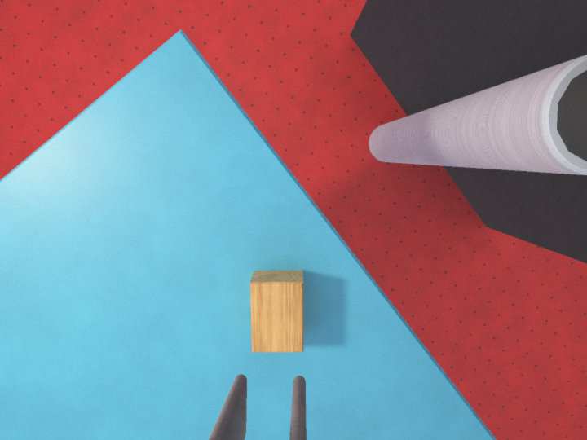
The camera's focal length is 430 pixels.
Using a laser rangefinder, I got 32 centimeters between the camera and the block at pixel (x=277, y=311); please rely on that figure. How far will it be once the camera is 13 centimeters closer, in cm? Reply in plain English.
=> It works out to 19 centimeters.
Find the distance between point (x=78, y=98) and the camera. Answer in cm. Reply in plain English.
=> That's 101.2 centimeters.
